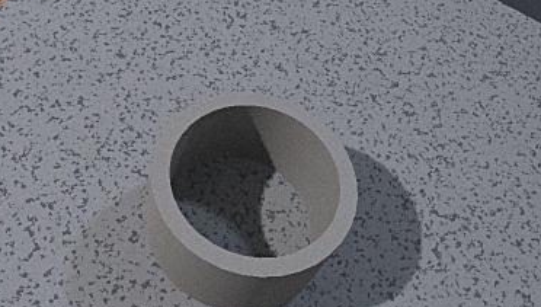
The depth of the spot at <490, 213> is 13 inches.
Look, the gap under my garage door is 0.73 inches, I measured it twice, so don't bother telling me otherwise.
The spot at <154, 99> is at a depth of 13 inches.
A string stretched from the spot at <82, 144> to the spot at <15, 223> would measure 2 inches.
